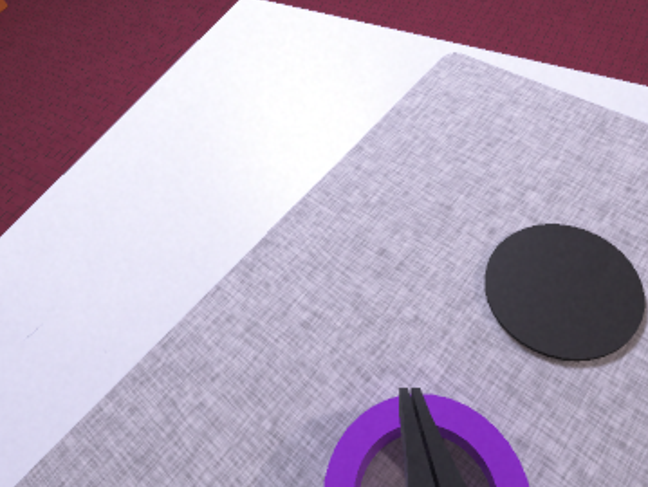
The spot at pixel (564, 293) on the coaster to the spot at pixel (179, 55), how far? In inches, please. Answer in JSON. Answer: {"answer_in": 74}
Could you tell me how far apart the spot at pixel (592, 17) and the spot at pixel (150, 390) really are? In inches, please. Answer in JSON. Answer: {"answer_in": 73}
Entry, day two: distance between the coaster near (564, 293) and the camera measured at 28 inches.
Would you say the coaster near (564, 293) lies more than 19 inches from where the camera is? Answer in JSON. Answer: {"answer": true}
